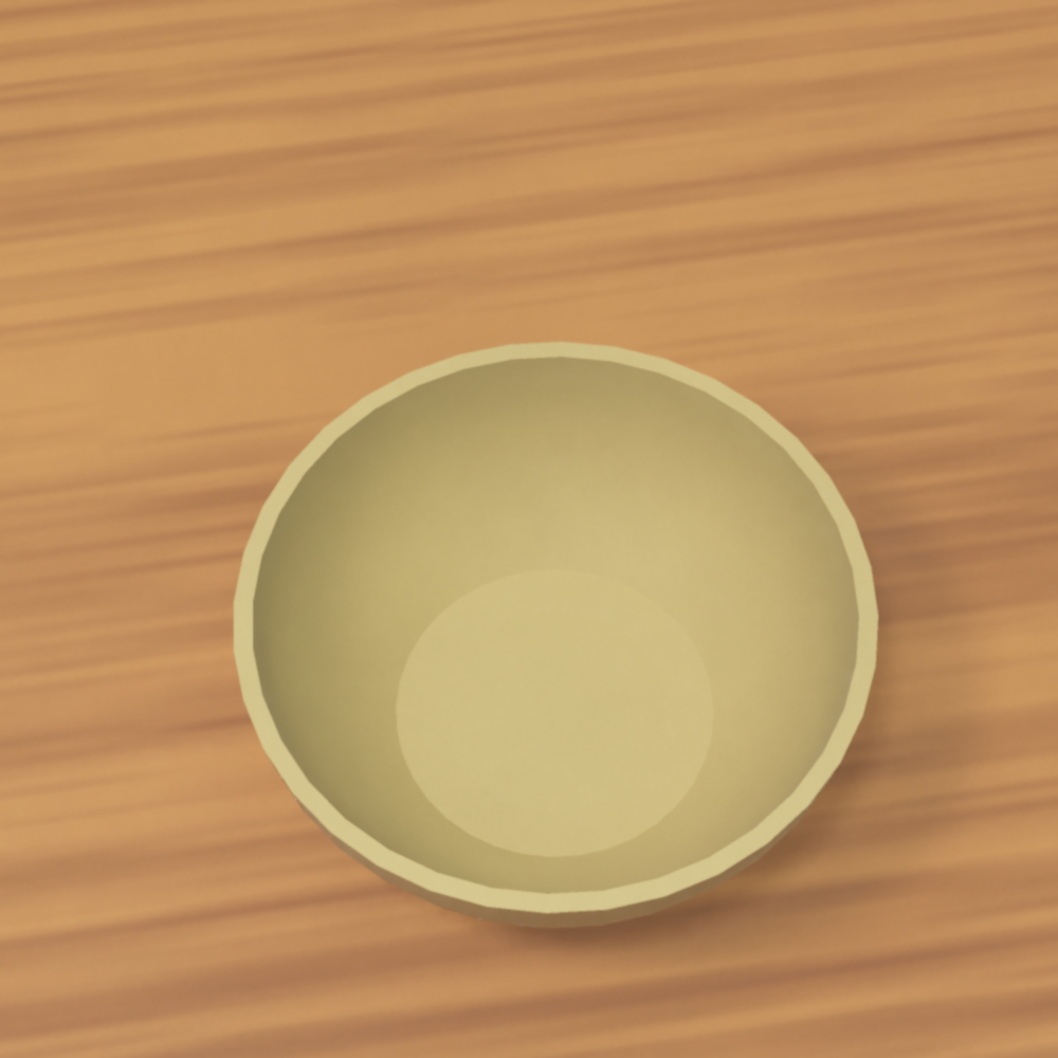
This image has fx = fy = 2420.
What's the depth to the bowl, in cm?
42.5 cm.
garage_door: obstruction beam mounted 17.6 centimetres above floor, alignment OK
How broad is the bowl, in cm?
10.2 cm.
